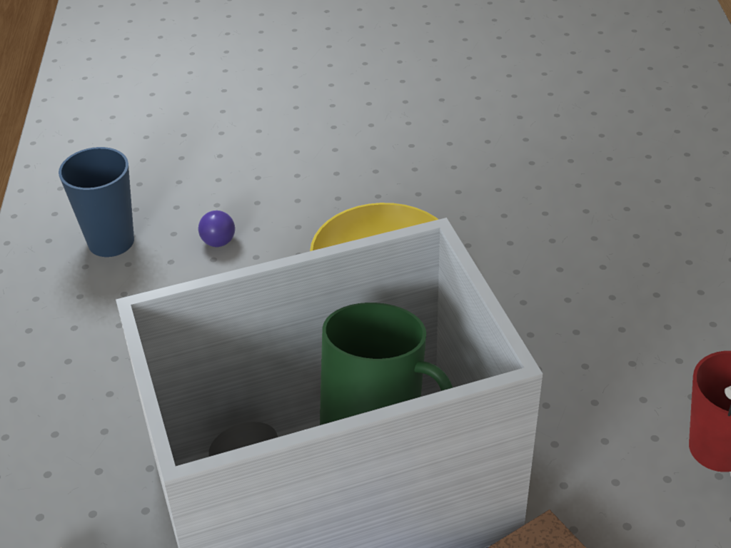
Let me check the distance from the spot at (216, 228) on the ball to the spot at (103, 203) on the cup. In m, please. Around 0.13 m
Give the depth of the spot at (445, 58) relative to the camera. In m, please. Around 1.62 m
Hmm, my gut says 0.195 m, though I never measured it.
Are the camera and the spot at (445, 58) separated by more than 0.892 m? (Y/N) Y
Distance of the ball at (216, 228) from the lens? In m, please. Around 1.309 m
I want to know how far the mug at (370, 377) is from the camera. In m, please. Around 0.934 m
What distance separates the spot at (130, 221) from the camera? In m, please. Around 1.32 m
